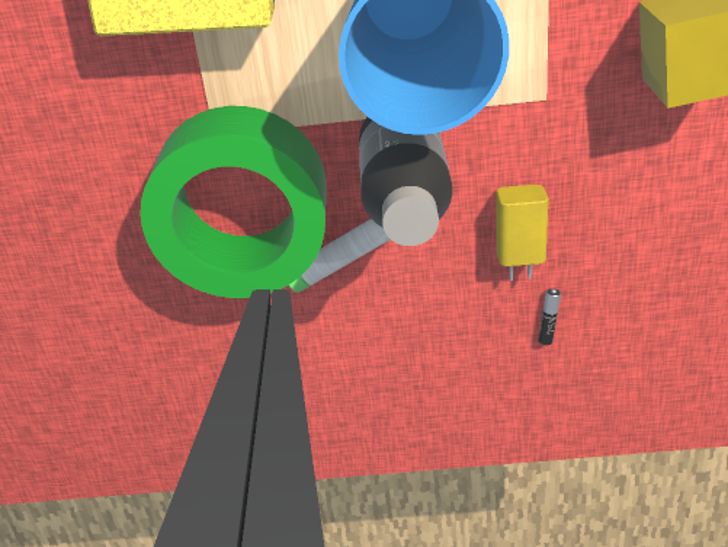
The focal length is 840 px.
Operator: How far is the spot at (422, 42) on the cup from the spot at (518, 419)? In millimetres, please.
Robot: Straight line: 323mm.
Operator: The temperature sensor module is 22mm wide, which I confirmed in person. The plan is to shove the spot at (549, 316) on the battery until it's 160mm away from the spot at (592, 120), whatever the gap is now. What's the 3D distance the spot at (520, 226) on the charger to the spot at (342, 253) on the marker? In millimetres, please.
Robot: 119mm or so.
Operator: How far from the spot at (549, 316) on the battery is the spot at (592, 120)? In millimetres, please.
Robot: They're about 147mm apart.
